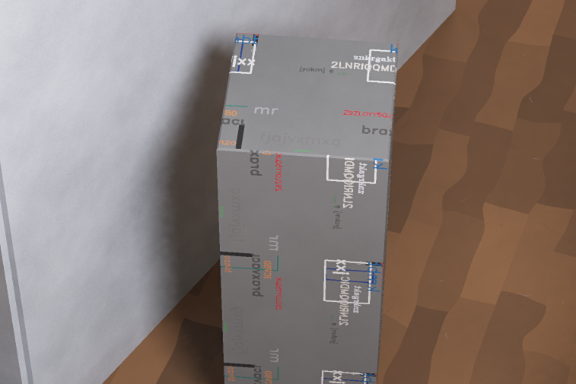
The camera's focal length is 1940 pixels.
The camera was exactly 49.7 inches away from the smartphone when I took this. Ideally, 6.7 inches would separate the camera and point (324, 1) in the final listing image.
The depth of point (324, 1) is 39.5 inches.
